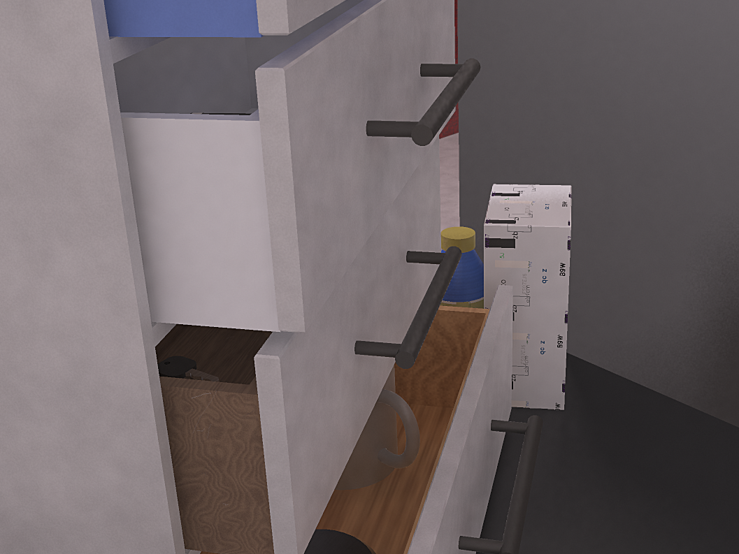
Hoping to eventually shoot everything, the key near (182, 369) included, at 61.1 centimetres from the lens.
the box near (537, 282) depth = 82.1 centimetres
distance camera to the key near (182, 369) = 66.4 centimetres
